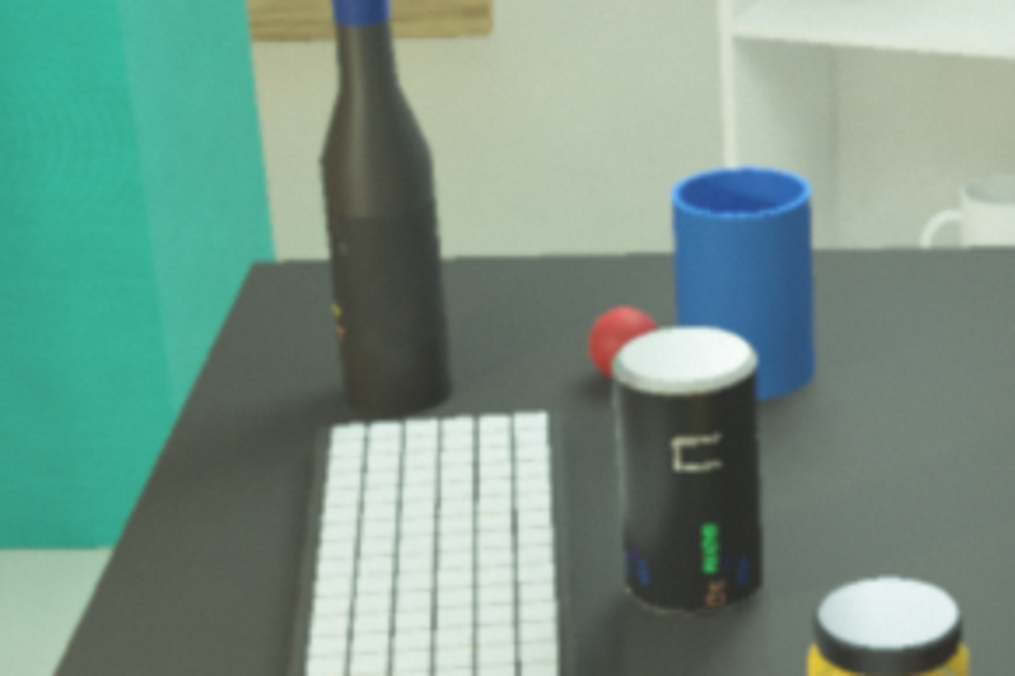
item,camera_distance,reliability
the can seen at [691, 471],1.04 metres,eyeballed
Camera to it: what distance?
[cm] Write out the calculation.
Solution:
True span ≈ 6.3 cm
Opposite edges: (622, 476), (759, 468)
Apparent span = √((759 - 622)² + (476 - 468)²) = 137 px
Focal length ≈ 2900 px
Distance = focal length · true span / apparent span = 2900 · 6.3 / 137 = 133.4 cm
